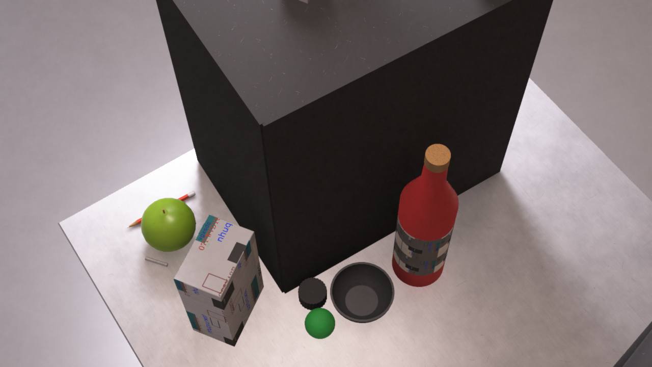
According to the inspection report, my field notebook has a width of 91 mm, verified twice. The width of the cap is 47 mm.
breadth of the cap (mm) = 47
